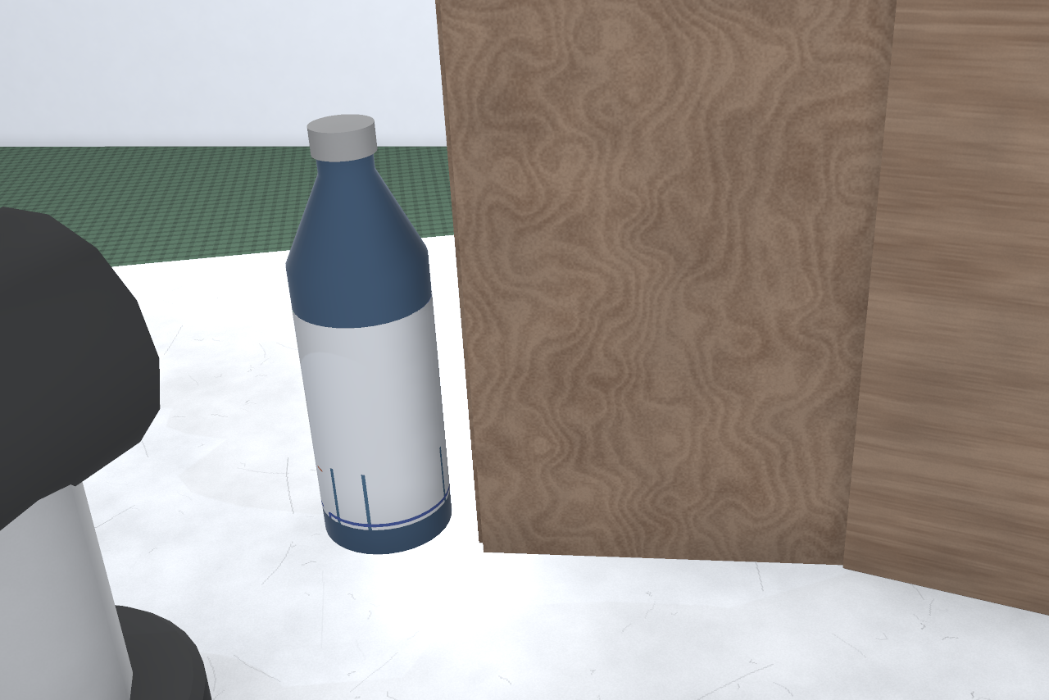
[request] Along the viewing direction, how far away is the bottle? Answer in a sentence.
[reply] It's about 0.53 m away.
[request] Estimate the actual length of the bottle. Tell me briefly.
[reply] 0.218 m or so.
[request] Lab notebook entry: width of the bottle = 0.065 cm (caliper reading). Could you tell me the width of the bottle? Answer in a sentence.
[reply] That 0.065 cm doesn't fit this picture. I'd estimate 0.065 m.
